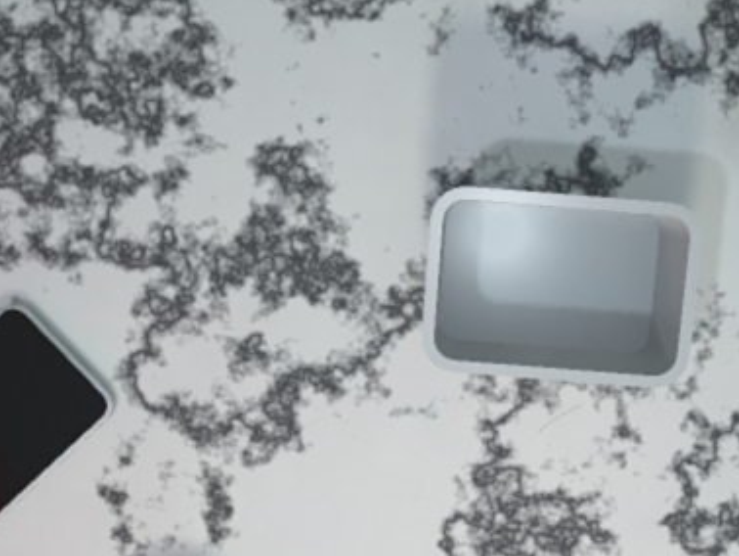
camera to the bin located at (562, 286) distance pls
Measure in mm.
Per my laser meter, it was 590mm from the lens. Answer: 590mm
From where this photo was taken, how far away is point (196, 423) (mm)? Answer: 629mm
